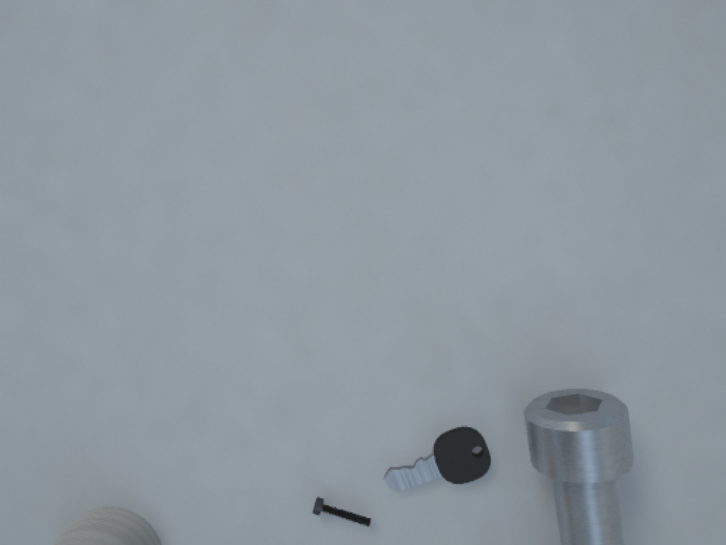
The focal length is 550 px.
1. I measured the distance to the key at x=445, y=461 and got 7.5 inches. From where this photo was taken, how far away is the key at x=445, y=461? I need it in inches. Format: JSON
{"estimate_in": 7.5}
